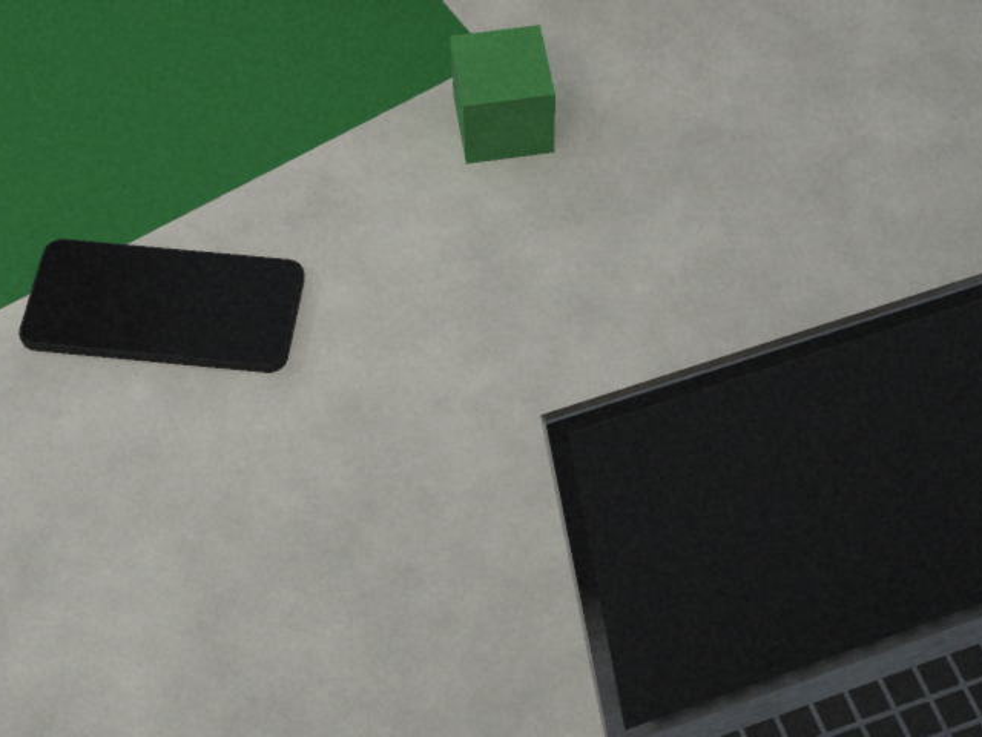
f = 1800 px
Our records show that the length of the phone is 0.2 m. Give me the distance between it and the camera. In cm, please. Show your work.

Real size ≈ 20.0 cm (from the question)
Endpoints: (31, 292), (296, 317)
Size in the image = √((296 - 31)² + (317 - 292)²) = 266 px
Distance from the camera = focal length · real size / size in the image = 1800 · 20.0 / 266 = 135.3 cm
